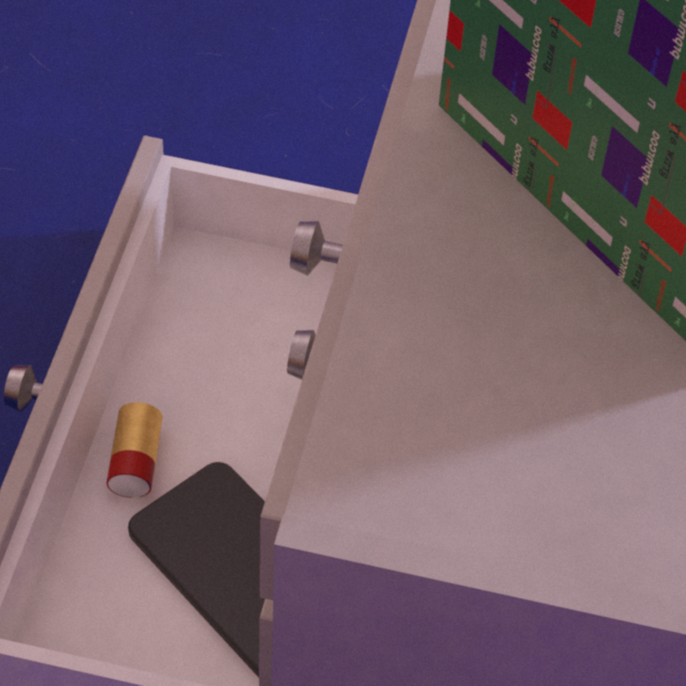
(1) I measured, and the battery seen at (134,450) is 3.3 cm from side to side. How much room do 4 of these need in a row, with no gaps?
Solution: 13.2 cm
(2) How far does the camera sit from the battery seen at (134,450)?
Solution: 142.8 cm
